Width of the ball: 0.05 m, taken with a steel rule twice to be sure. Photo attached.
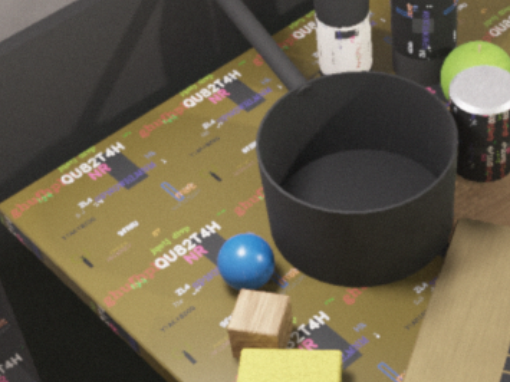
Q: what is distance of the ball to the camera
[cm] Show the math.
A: True size = 5.0 cm, as given
Edges: (217, 262), (273, 262)
Apparent size = 273 - 217 = 56 px
Focal length ≈ 1240 px
Depth = focal length × true size / apparent size = 1240 × 5.0 / 56 = 110.7 cm
